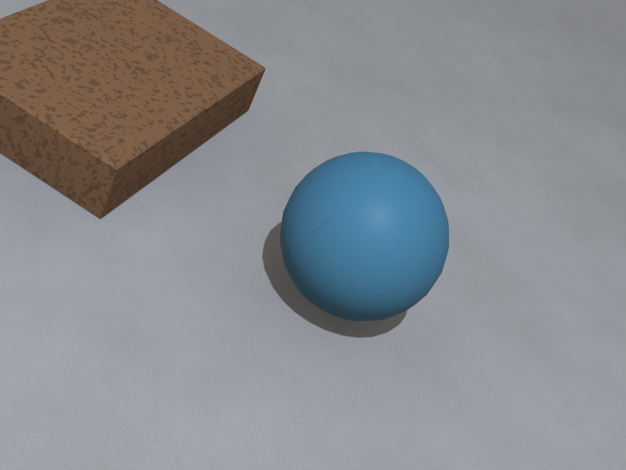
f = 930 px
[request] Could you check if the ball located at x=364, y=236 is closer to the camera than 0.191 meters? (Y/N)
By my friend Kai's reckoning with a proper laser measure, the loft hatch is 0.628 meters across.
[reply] N
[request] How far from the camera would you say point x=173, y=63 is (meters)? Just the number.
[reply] 0.358
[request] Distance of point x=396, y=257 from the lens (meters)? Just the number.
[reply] 0.287
